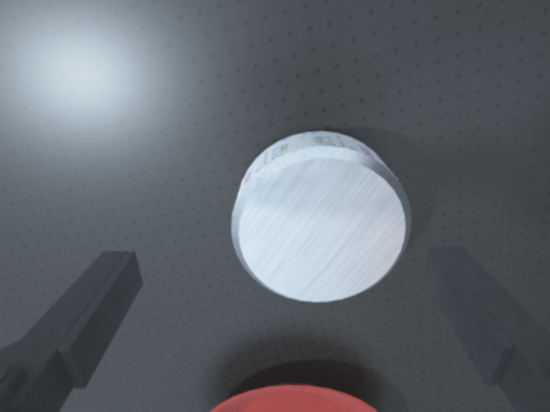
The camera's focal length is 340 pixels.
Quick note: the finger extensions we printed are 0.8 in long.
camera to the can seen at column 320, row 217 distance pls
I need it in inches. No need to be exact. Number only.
6
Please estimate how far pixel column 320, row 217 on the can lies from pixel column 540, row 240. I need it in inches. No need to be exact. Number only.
6
